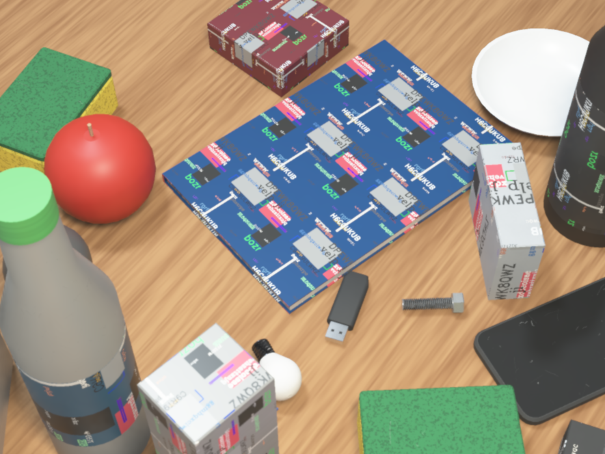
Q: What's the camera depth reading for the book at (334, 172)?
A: Seen from the camera, the book at (334, 172) lies at a depth of 743 millimetres.
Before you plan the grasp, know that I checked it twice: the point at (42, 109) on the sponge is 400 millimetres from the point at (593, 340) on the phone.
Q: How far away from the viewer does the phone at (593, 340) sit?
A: The distance between the lens and the phone at (593, 340) is 660 millimetres.
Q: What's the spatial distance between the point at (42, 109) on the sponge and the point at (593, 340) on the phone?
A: Measured point to point, the point at (42, 109) on the sponge and the point at (593, 340) on the phone are 400 millimetres apart.
